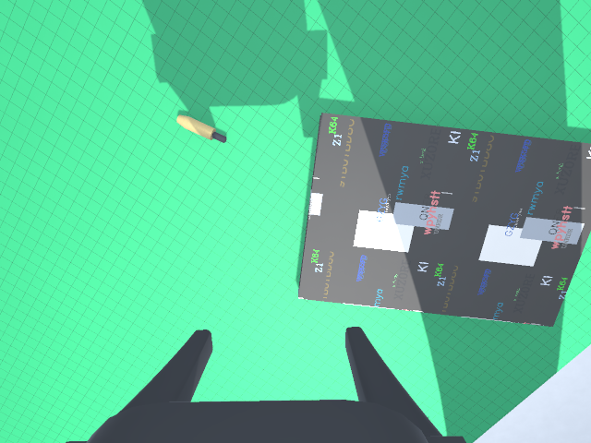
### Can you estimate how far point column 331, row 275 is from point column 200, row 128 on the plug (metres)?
0.159

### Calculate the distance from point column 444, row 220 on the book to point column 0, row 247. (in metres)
0.395

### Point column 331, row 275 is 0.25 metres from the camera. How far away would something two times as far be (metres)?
0.5

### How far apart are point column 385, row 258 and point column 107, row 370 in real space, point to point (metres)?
0.317

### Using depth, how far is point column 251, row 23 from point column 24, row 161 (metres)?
0.233

